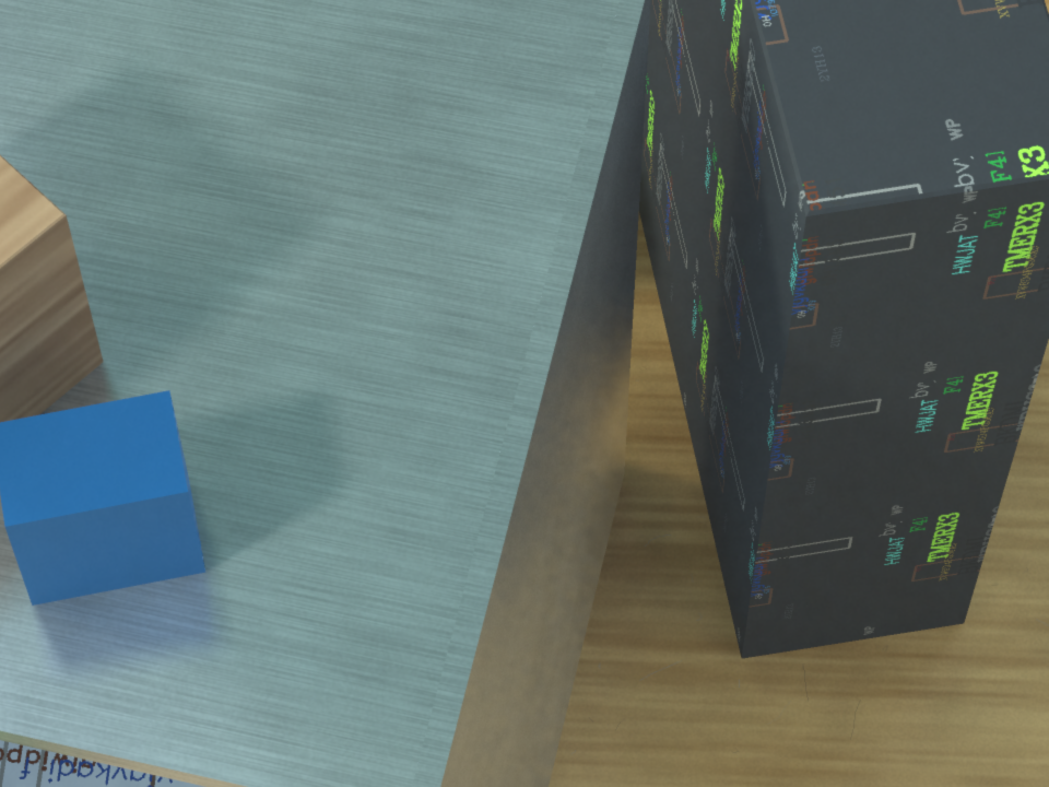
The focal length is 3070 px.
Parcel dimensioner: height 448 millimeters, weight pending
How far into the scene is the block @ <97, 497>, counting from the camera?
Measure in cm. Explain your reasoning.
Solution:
Actual size ≈ 3.5 cm
Edge pixels: (4, 516), (188, 481)
Size in the image = √((188 − 4)² + (516 − 481)²) = 187 px
Distance from the camera = focal length × actual size ÷ size in the image = 3070 × 3.5 ÷ 187 = 57.5 cm
